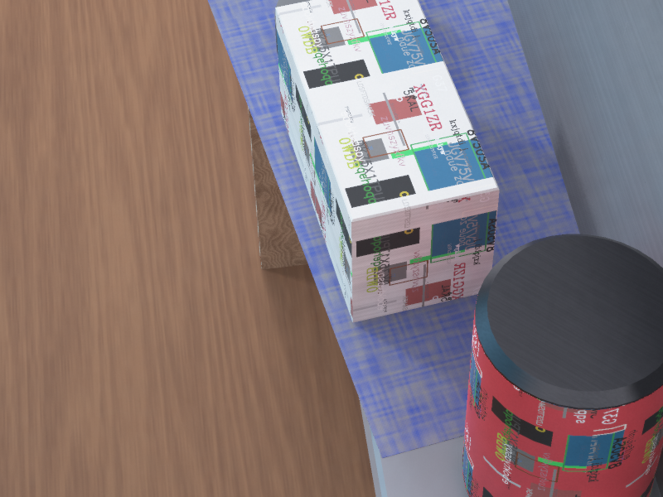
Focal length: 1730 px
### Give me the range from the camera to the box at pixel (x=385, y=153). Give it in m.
Around 0.693 metres

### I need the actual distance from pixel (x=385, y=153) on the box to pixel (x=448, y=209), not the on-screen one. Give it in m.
Around 0.035 metres

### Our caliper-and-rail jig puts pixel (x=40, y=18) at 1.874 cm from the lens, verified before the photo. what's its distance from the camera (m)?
1.874 cm can't be right. It looks like about 1.874 metres.

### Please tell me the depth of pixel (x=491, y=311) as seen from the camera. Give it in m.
Around 0.594 metres

